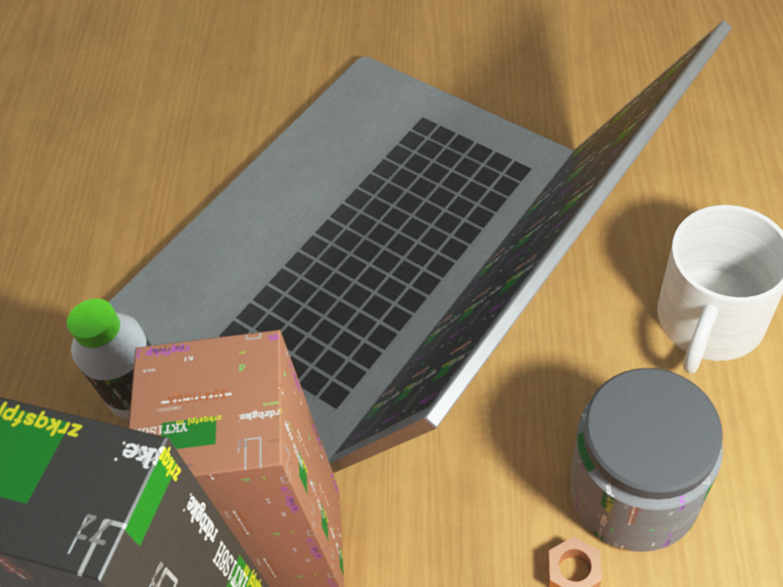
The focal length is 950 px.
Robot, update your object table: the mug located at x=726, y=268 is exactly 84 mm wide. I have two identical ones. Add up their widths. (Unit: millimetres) 168 mm.
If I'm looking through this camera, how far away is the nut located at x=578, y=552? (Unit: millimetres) 660 mm.
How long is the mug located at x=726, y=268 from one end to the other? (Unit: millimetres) 122 mm.
